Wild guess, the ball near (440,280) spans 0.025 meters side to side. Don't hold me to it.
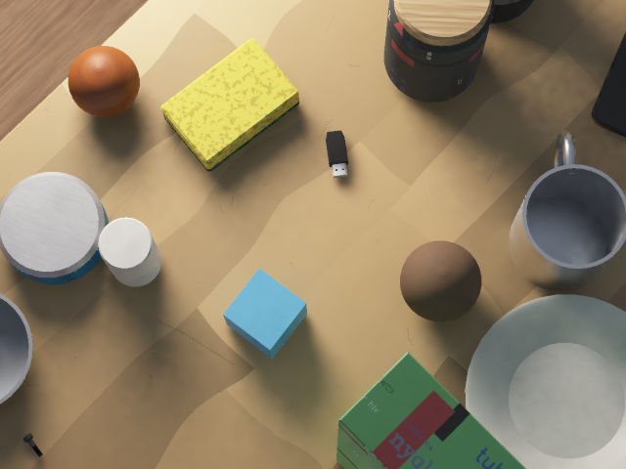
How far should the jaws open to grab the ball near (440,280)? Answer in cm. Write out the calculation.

Depth ≈ 115.1 cm
Endpoints: (412, 252), (469, 310)
Apparent span = √((469 − 412)² + (310 − 252)²) = 81 px
Focal length ≈ 1520 px
Real span = depth × apparent span ÷ focal length = 115.1 × 81 ÷ 1520 = 6.1 cm
